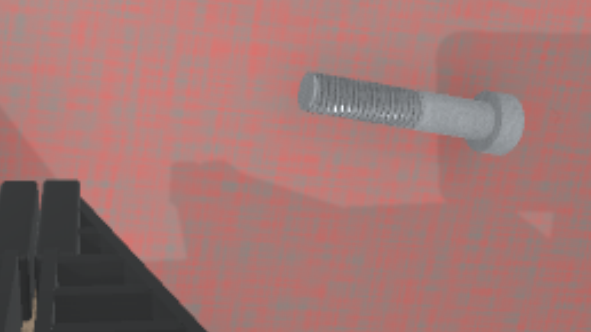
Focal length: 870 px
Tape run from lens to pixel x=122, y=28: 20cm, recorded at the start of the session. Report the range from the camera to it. 20cm.
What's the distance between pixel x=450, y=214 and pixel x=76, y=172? Approx. 10.2cm.
